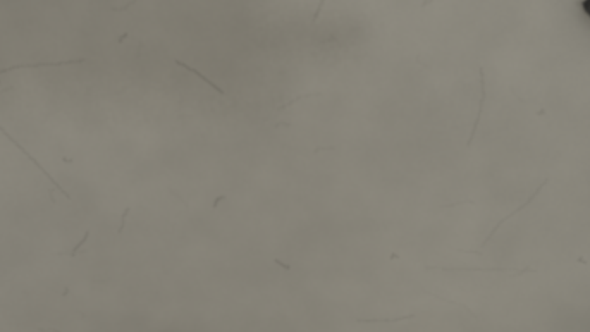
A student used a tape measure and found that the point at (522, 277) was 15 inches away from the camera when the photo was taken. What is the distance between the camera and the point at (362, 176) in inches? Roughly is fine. 14 inches
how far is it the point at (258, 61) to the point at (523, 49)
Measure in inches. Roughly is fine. 4 inches
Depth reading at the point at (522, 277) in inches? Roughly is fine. 15 inches
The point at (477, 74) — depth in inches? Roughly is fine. 13 inches
